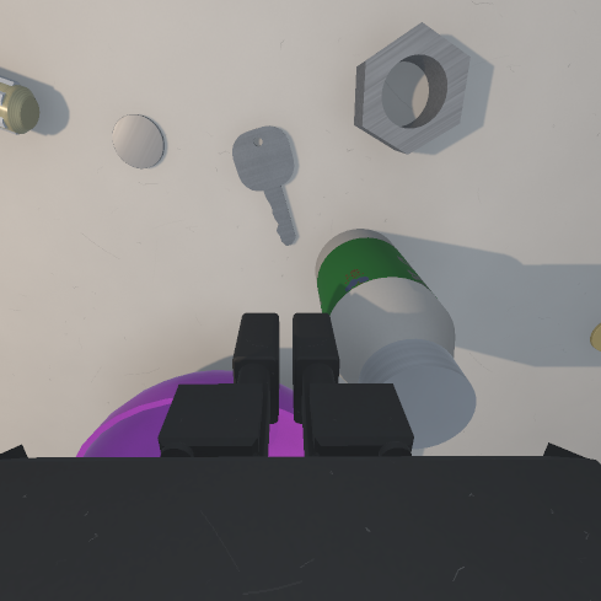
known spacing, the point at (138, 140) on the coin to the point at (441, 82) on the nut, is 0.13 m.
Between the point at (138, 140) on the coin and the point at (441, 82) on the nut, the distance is 0.13 m.
